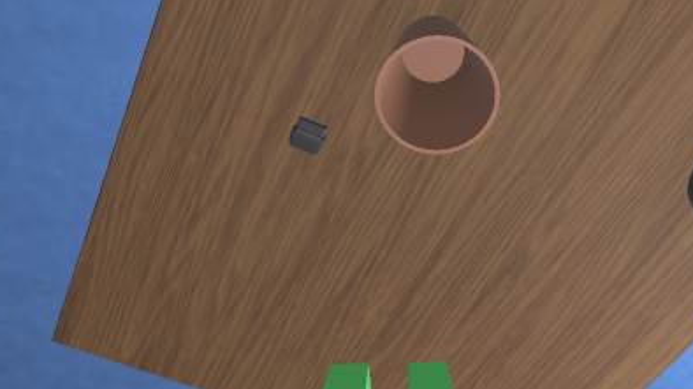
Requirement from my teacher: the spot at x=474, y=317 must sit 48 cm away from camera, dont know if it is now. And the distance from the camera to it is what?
Approximately 57.3 cm

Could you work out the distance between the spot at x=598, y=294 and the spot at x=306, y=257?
Approximately 30.1 cm

